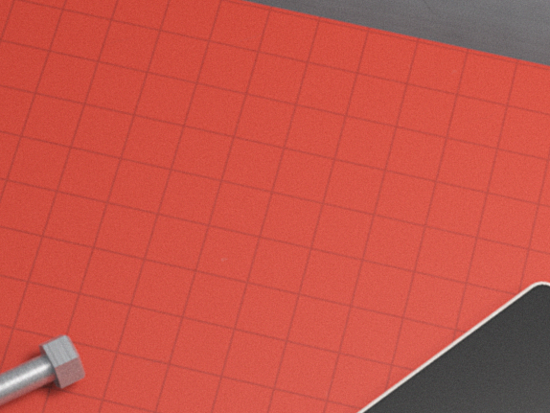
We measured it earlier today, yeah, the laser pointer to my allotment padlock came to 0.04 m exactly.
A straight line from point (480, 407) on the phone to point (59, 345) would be 0.23 m long.
